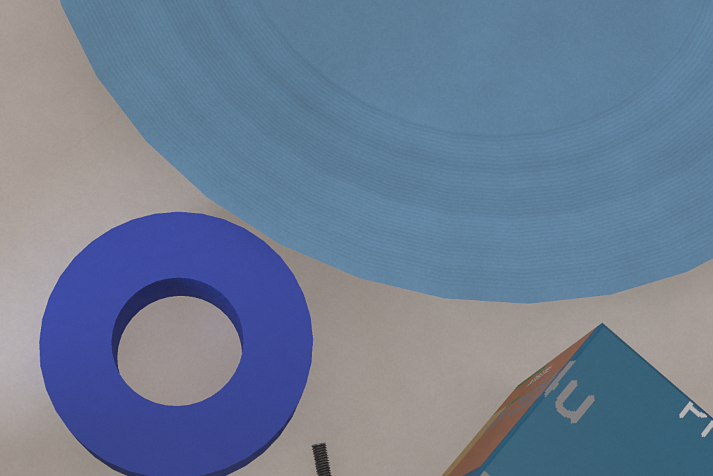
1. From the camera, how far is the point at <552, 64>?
~0.352 meters
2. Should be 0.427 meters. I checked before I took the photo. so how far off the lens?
0.427 meters
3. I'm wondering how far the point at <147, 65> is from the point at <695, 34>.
~0.192 meters
